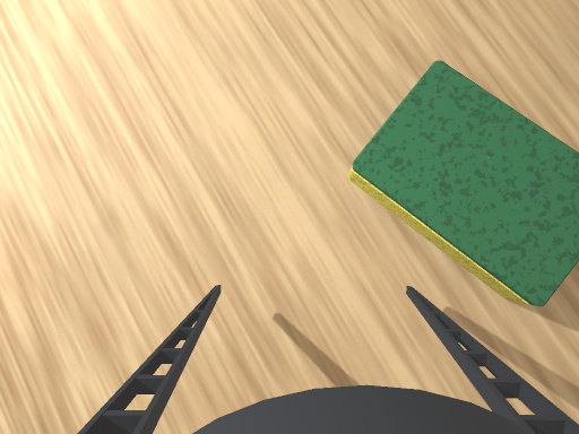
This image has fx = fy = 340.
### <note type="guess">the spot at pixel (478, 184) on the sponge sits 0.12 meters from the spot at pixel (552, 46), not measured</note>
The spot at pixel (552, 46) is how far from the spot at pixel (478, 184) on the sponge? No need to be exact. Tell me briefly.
About 0.11 meters, straight-line.

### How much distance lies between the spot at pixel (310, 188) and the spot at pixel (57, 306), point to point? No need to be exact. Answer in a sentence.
It's about 0.17 meters.

